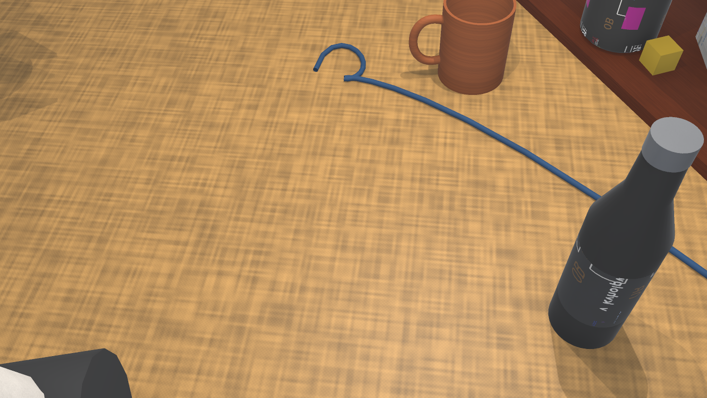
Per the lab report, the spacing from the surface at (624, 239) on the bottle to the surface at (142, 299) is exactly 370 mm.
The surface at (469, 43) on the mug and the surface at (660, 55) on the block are 192 mm apart.
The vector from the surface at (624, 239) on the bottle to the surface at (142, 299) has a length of 370 mm.
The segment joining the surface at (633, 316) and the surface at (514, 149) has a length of 190 mm.
